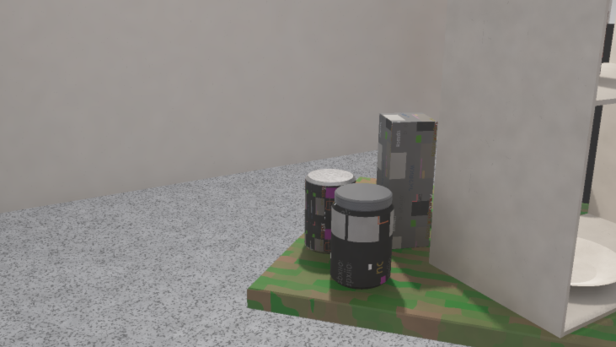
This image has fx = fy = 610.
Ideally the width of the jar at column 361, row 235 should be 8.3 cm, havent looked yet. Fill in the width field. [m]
0.078
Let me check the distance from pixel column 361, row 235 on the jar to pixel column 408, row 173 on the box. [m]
0.159
